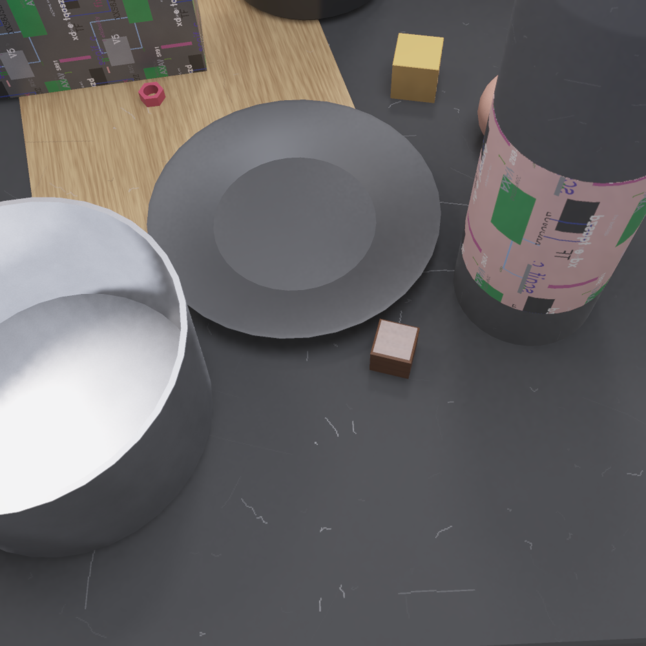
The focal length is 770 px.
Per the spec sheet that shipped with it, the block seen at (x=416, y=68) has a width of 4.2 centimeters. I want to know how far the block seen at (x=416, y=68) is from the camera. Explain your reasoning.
Physical size = 4.2 cm (given)
Opposite edges: (393, 64), (438, 70)
Size in the image = sqrt((438 - 393)^2 + (70 - 64)^2) = 45 px
Distance from the camera = focal length * physical size / size in the image = 770 * 4.2 / 45 = 71.9 cm
